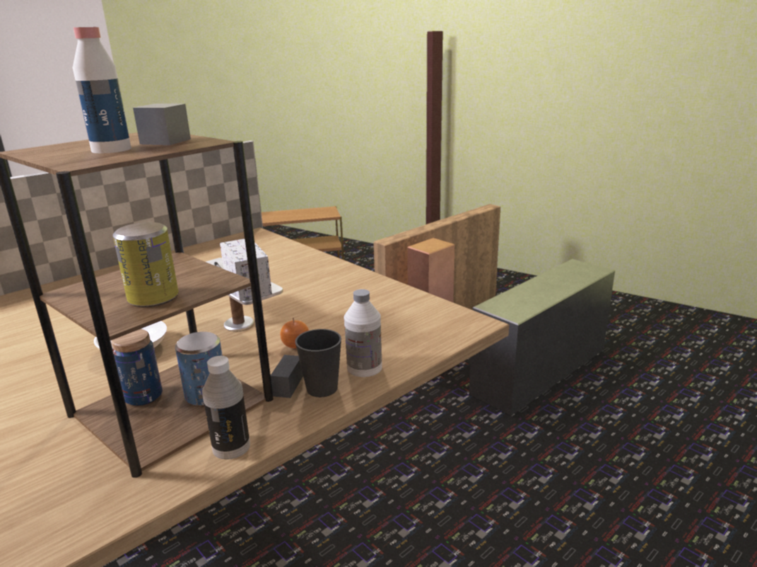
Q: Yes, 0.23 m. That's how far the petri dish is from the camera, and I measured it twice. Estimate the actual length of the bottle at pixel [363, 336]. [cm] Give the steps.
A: Distance ≈ 105.8 cm
Edge pixels: (361, 289), (364, 376)
Apparent size = √((364 − 361)² + (376 − 289)²) = 87 px
Focal length ≈ 580 px
Physical size = distance × apparent size ÷ focal length = 105.8 × 87 ÷ 580 = 15.9 cm
